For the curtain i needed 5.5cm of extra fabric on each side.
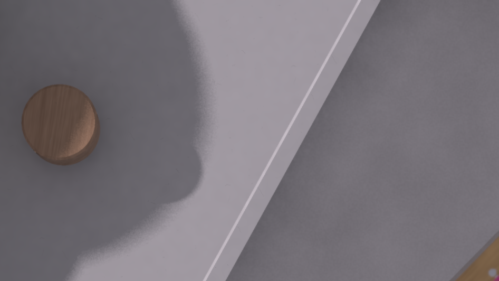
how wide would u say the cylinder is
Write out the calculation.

Distance ≈ 69.1 cm
Endpoints: (32, 95), (90, 153)
Size in pixels = √((90 − 32)² + (153 − 95)²) = 82 px
Focal length ≈ 1690 px
Physical size = distance × size in pixels / focal length = 69.1 × 82 / 1690 = 3.4 cm
